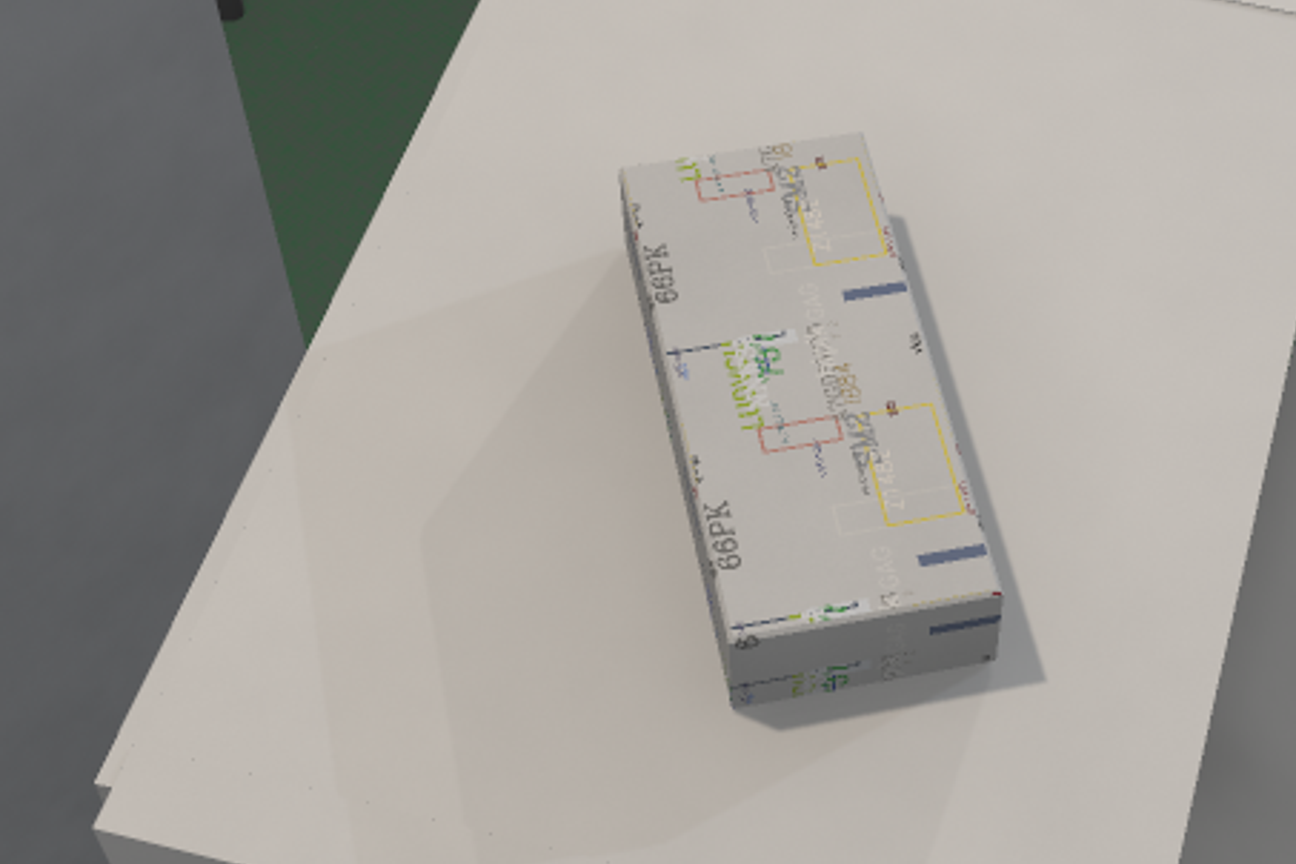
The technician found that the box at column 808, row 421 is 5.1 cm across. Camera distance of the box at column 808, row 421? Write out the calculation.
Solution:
Real span ≈ 5.1 cm (given)
Edge pixels: (674, 445), (936, 385)
Span in pixels = √((936 - 674)² + (445 - 385)²) = 269 px
Focal length ≈ 2600 px
Depth = focal length · real span / span in pixels = 2600 · 5.1 / 269 = 49.3 cm
